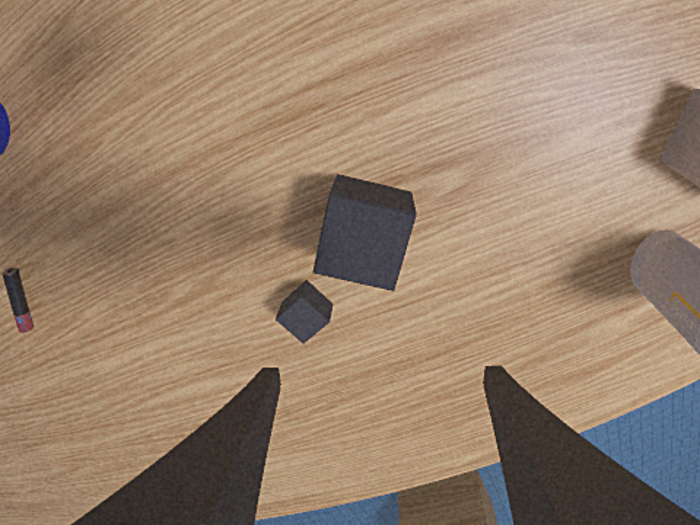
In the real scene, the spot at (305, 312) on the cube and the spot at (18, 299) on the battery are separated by 9.1 in, point to point.
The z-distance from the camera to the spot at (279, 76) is 9.4 in.
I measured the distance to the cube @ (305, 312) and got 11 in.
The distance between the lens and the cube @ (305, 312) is 11 in.
